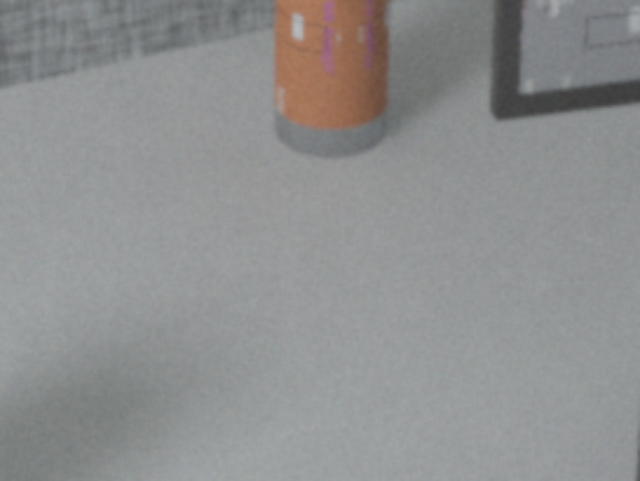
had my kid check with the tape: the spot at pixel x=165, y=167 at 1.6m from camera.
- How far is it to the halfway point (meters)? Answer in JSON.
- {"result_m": 0.8}
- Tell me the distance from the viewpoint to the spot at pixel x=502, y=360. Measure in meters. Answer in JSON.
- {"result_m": 1.47}
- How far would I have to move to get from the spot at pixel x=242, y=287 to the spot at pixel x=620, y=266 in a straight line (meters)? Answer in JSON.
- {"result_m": 0.16}
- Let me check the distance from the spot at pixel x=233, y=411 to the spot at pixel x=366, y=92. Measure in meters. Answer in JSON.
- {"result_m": 0.21}
